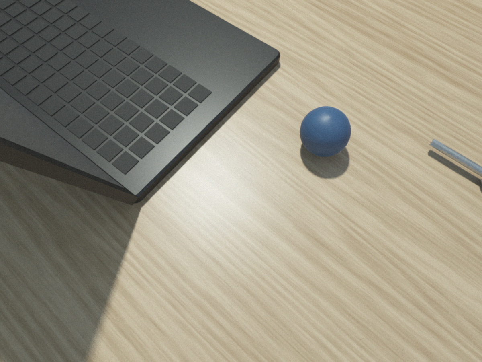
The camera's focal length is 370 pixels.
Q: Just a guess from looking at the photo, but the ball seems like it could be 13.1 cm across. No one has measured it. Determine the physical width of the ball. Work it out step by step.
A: Distance ≈ 30.8 cm
Edge pixels: (299, 131), (350, 131)
Size in pixels = 350 - 299 = 51 px
Physical size = distance × size in pixels / focal length = 30.8 × 51 / 370 = 4.2 cm
